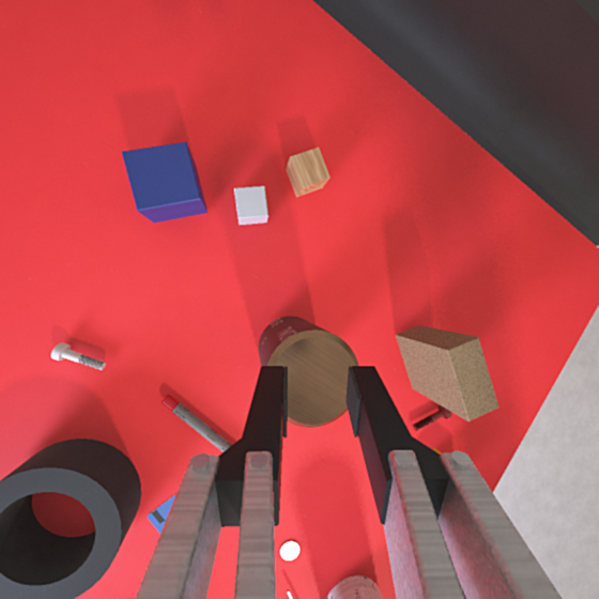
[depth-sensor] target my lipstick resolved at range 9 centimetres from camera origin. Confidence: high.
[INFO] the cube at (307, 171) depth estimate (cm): 28
